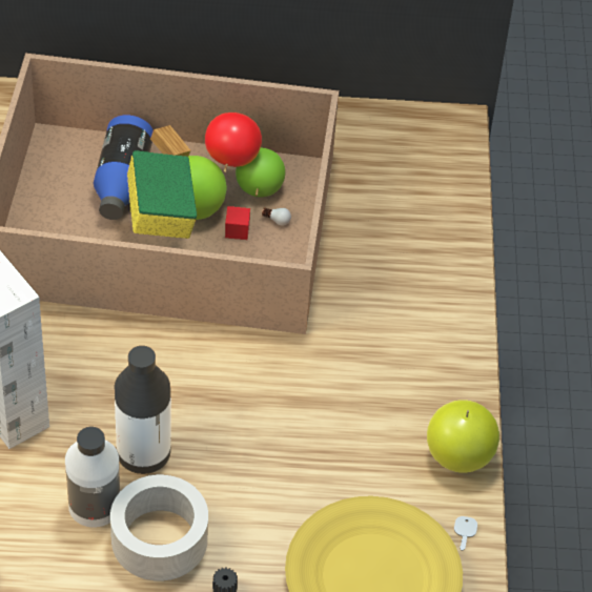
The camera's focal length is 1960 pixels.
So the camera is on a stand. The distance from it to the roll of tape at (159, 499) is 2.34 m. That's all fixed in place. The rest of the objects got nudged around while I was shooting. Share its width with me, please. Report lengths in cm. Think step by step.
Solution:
Depth ~ 234.0 cm (your figure)
Edges: (110, 527), (207, 527)
Size in pixels = 207 - 110 = 97 px
Real size = depth * size in pixels / focal length = 234.0 * 97 / 1960 = 11.6 cm
